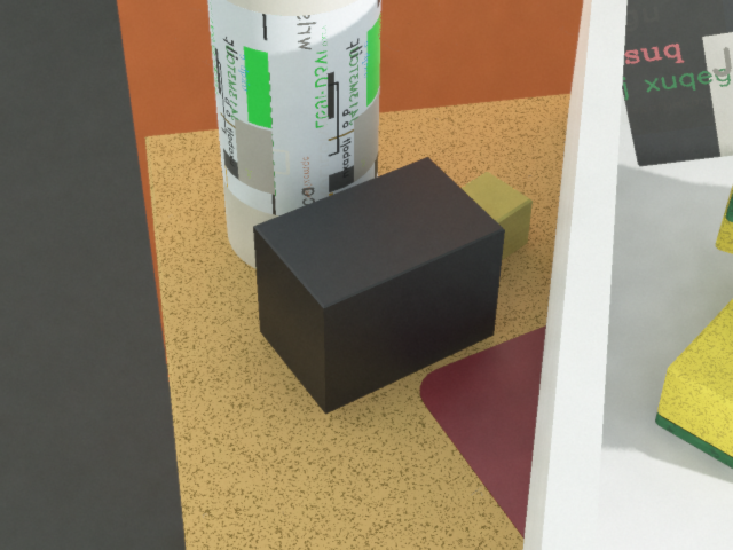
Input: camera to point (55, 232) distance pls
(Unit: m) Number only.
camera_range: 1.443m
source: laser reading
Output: 1.443
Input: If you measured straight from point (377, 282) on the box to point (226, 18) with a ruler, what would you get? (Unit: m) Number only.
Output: 0.114
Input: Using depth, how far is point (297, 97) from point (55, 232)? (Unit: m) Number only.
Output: 0.974
